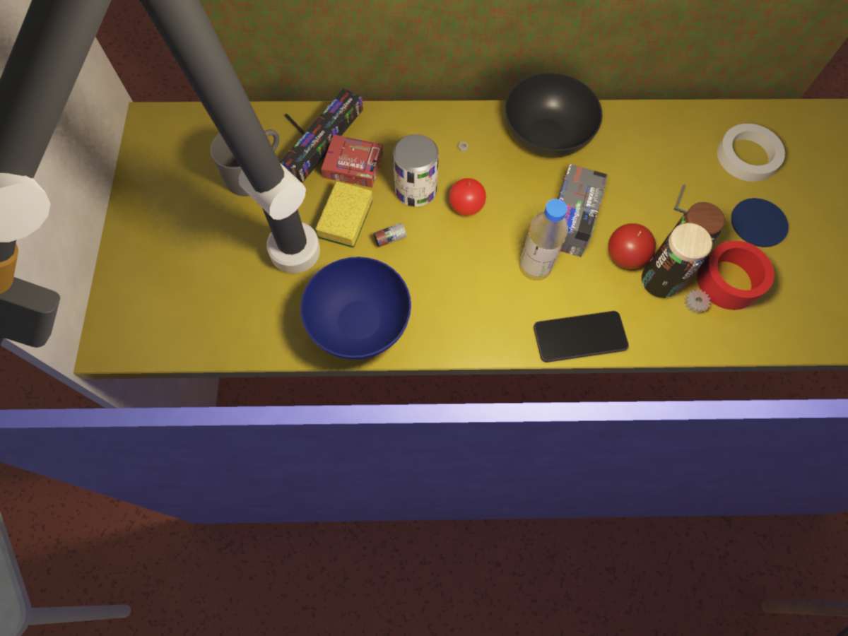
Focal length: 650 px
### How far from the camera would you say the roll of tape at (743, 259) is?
Measured from the camera, the roll of tape at (743, 259) is 1071 millimeters away.

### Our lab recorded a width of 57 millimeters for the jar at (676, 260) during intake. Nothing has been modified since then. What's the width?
The physical width of the jar at (676, 260) comes out to 57 millimeters.

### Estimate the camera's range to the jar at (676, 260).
The camera sees the jar at (676, 260) at a depth of 873 millimeters.

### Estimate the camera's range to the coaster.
The distance from the camera to the coaster is 1021 millimeters.

